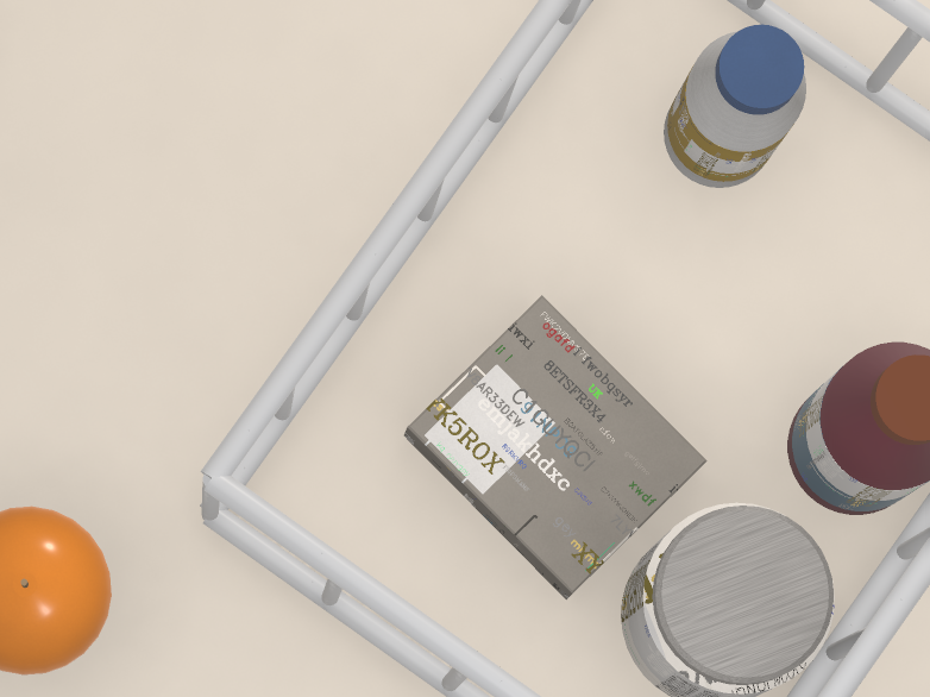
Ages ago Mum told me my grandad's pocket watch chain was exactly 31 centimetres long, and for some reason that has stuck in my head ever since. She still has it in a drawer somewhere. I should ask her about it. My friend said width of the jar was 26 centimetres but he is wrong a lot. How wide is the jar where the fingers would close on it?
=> The width of the jar is 7 centimetres.
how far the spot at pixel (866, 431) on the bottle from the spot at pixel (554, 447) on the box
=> The segment joining the spot at pixel (866, 431) on the bottle and the spot at pixel (554, 447) on the box has a length of 14 centimetres.
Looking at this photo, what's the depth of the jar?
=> The camera is separated from the jar by 166 centimetres.
